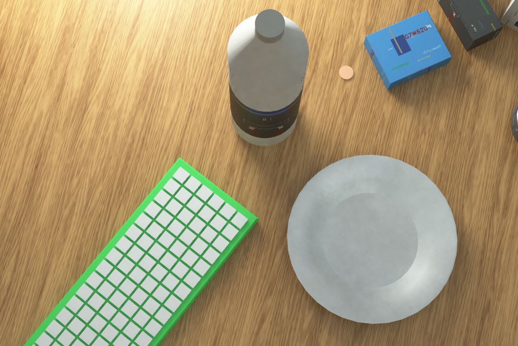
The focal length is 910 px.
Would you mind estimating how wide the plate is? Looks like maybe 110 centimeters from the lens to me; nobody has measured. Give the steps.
Depth ≈ 114.7 cm
Opposite edges: (295, 200), (448, 277)
Span in the image = √((448 - 295)² + (277 - 200)²) = 171 px
Physical span = depth × span in the image / focal length = 114.7 × 171 / 910 = 21.6 cm
